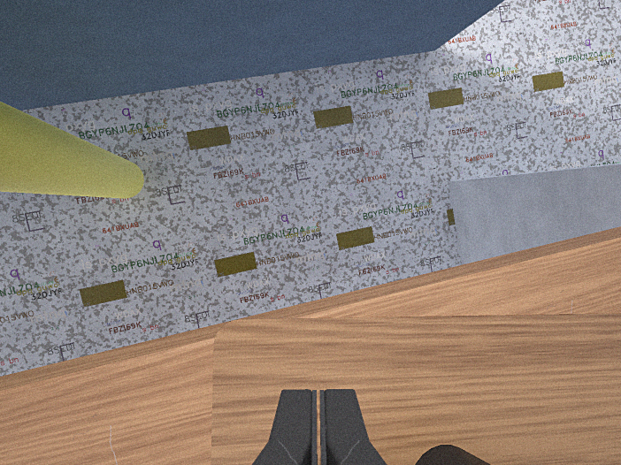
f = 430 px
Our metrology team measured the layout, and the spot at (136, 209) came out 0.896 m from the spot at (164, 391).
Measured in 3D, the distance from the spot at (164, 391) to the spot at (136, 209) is 0.896 m.
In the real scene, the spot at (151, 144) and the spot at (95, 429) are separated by 0.917 m, point to point.
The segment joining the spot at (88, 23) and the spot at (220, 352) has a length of 0.609 m.
